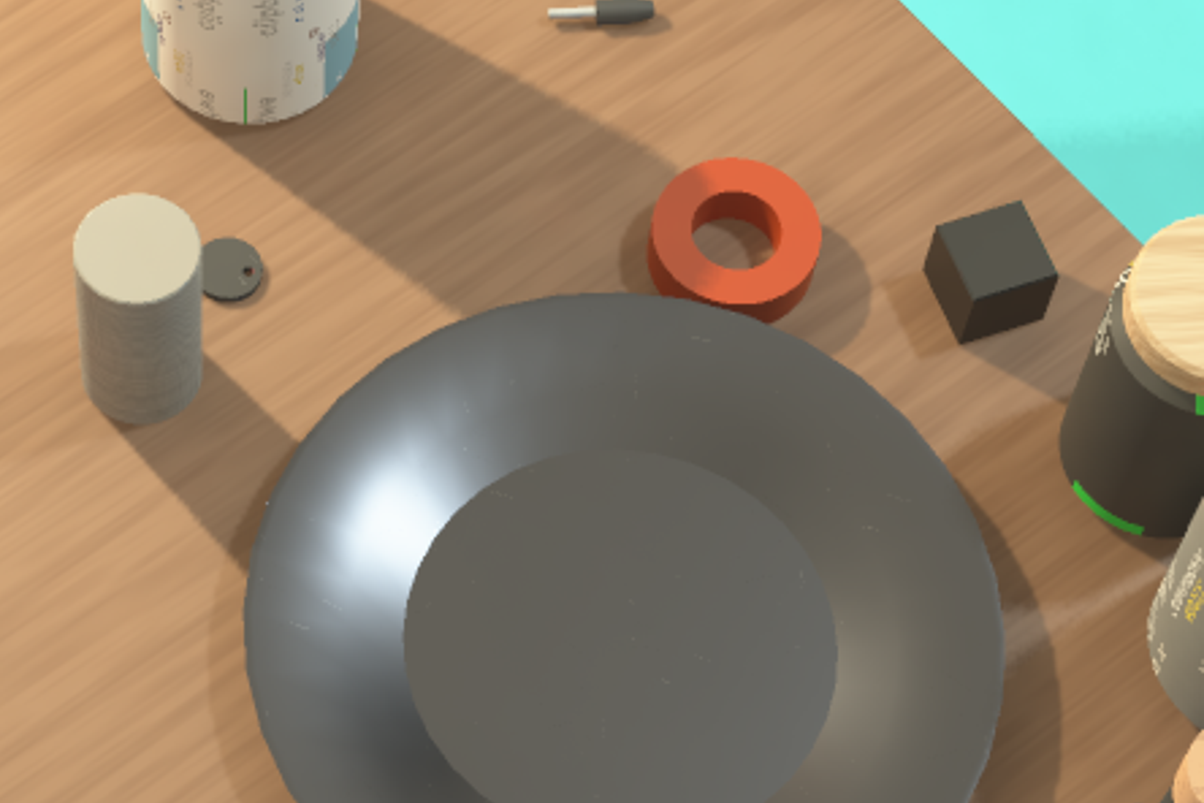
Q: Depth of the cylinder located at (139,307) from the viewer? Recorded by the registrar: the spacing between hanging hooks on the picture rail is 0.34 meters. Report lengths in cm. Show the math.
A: Real span ~ 4.1 cm
Endpoints: (76, 312), (200, 306)
Span in pixels = sqrt((200 - 76)**2 + (312 - 306)**2) = 124 px
Focal length ~ 4000 px
Depth = focal length * real span / span in pixels = 4000 * 4.1 / 124 = 132.3 cm
